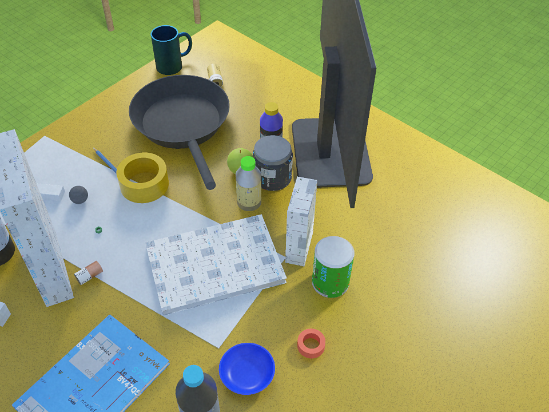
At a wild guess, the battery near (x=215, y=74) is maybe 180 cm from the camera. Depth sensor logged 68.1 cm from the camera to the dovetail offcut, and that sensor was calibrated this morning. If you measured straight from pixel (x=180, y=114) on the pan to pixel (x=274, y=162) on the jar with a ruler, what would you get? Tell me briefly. ~34.6 cm
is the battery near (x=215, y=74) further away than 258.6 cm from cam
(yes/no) no
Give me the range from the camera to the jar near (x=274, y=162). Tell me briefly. 139.5 cm.
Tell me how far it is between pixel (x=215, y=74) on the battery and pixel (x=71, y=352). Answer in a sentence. My estimate is 79.6 cm.
